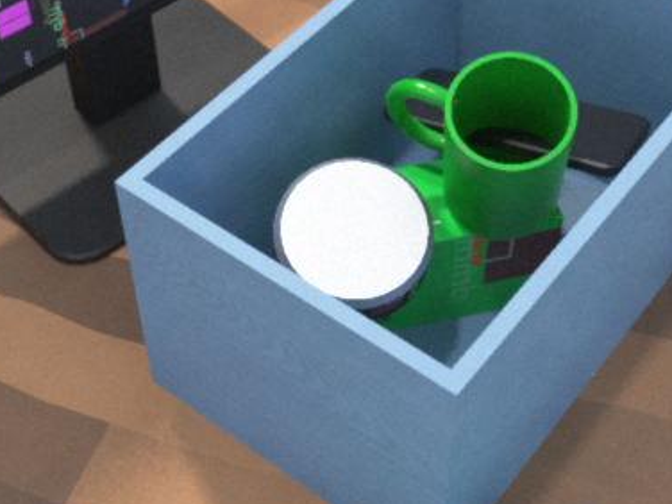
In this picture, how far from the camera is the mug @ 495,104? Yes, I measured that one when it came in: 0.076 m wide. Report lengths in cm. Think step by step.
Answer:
Actual size = 7.6 cm (your figure)
Opposite edges: (443, 170), (570, 90)
Size in the image = √((570 - 443)² + (170 - 90)²) = 150 px
Focal length ≈ 1340 px
Distance = focal length × actual size / size in the image = 1340 × 7.6 / 150 = 67.9 cm
